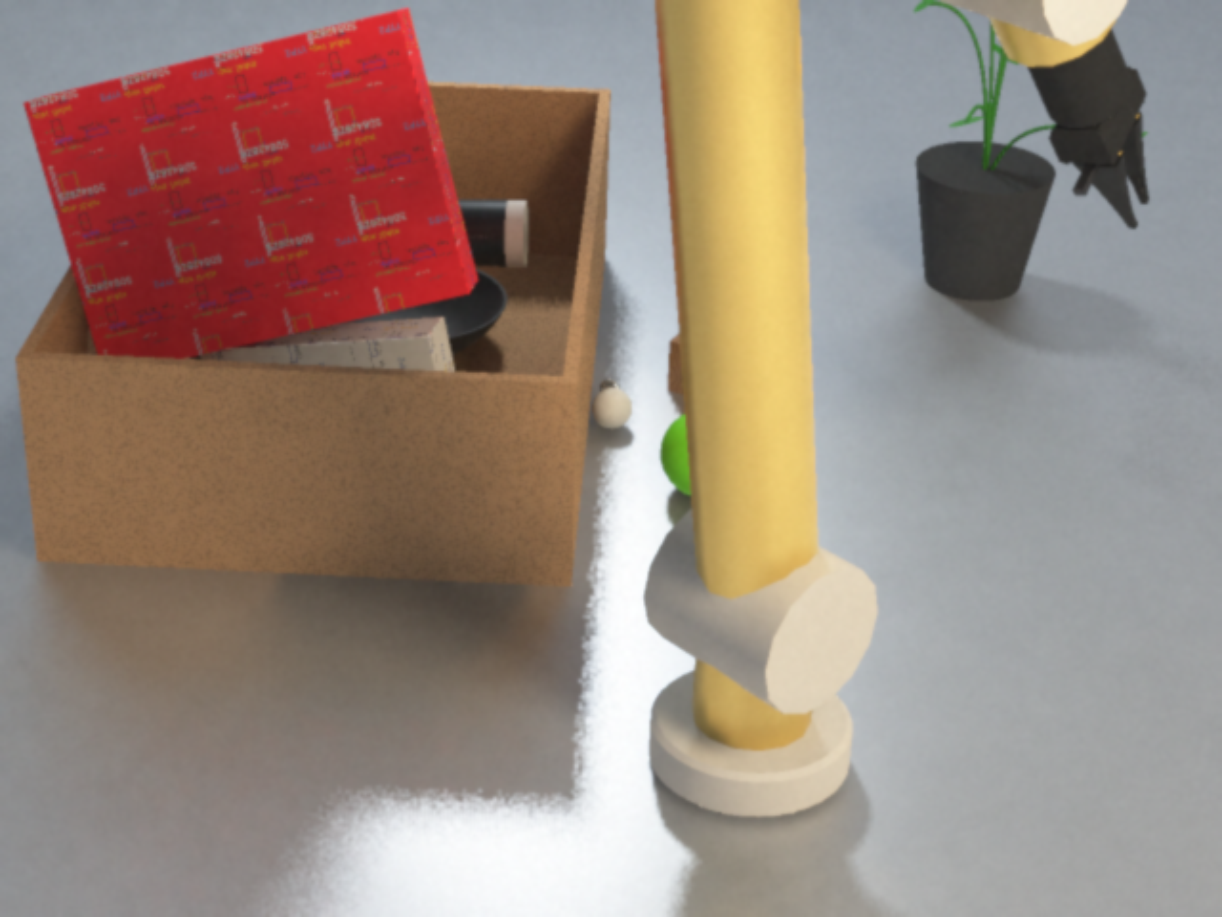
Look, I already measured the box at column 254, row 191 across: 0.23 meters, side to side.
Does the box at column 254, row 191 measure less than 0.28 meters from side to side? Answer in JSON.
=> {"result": true}
